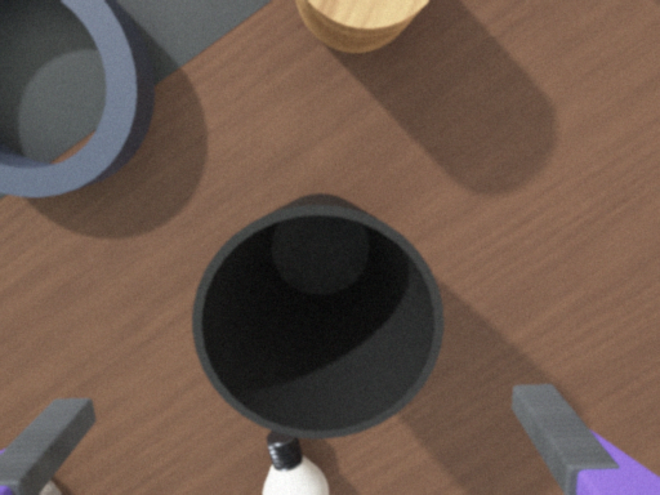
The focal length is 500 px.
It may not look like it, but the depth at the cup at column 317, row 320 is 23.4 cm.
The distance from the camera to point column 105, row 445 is 28.4 cm.
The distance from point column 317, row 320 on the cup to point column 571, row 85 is 16.5 cm.
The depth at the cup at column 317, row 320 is 23.4 cm.
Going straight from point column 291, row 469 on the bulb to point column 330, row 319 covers 8.9 cm.
